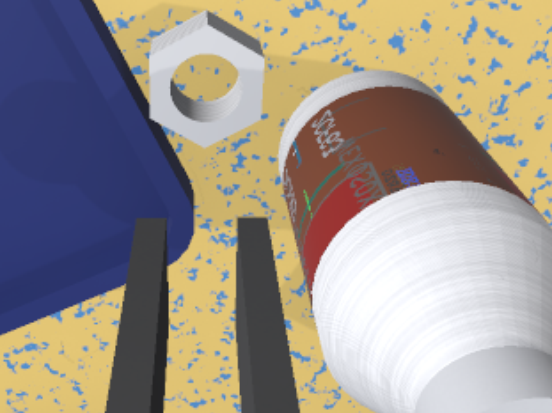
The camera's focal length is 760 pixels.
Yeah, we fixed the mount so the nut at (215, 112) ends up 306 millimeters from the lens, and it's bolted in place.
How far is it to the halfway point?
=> 153 millimeters.
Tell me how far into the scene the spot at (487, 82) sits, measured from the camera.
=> 328 millimeters.
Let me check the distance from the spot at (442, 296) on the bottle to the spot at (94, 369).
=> 231 millimeters.
